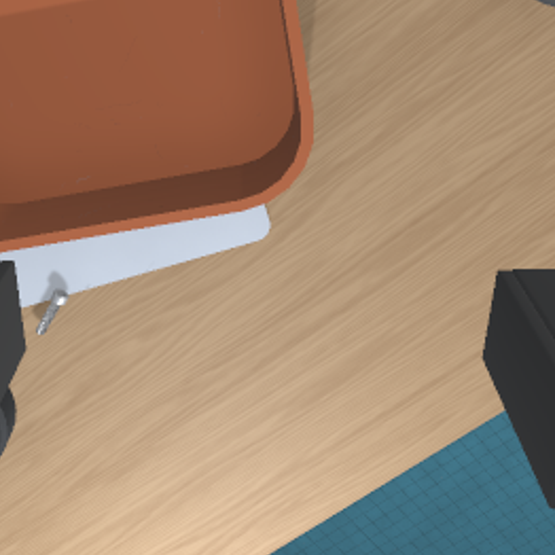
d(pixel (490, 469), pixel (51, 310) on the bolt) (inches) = 57.4
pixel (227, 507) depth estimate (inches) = 20.4
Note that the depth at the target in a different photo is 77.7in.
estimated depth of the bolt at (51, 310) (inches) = 16.9
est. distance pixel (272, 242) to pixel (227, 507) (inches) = 8
